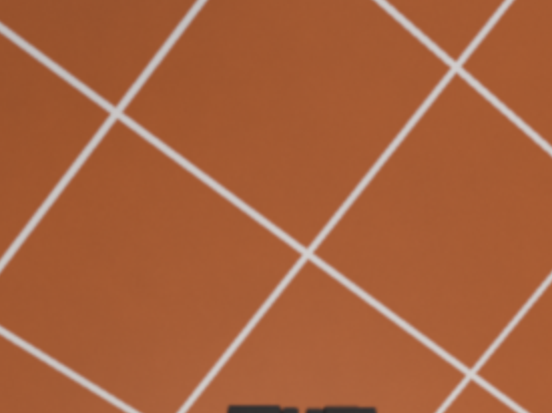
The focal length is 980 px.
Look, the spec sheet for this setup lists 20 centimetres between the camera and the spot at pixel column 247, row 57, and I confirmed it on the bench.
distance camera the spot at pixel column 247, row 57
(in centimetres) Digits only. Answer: 20
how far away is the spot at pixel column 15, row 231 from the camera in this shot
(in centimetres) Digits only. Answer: 19.9
